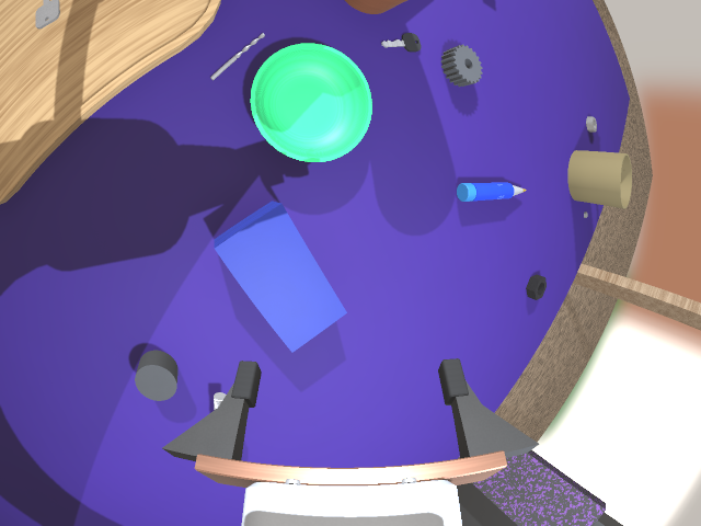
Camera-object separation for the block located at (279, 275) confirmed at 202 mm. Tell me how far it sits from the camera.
202 mm.
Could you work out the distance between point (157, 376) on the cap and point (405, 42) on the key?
350 mm.
